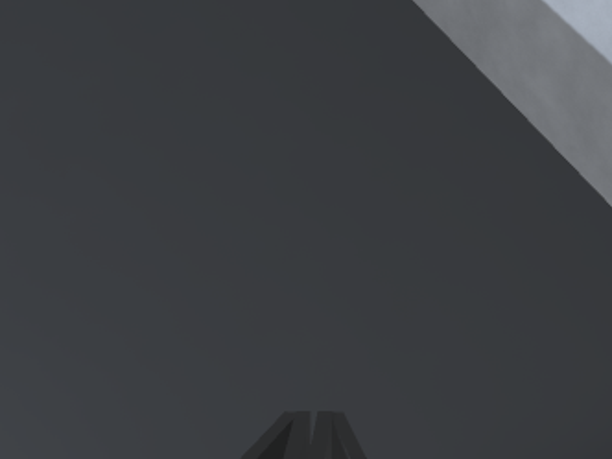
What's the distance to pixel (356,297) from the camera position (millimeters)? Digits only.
365
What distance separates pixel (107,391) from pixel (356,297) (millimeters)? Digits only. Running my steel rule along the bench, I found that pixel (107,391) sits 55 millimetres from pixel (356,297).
55
